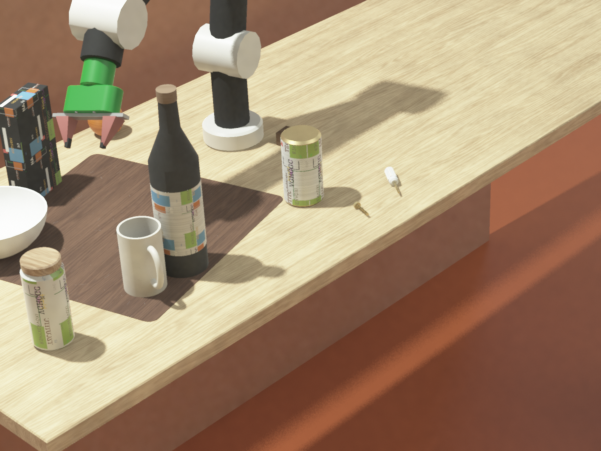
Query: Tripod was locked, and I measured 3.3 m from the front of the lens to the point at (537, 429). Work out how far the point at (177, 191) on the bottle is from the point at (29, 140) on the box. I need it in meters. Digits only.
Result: 0.37
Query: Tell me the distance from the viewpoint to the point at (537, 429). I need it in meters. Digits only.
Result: 3.3
